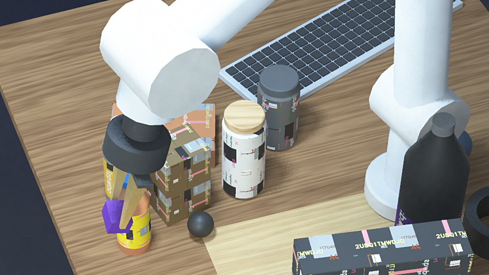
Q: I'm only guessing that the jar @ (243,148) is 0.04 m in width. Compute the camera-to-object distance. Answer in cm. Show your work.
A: True size: about 6.3 cm
Edges: (222, 148), (265, 149)
Apparent size = sqrt((265 - 222)^2 + (149 - 148)^2) = 43 px
Focal length: about 1480 px
Depth = focal length * true size / apparent size = 1480 * 6.3 / 43 = 216.8 cm
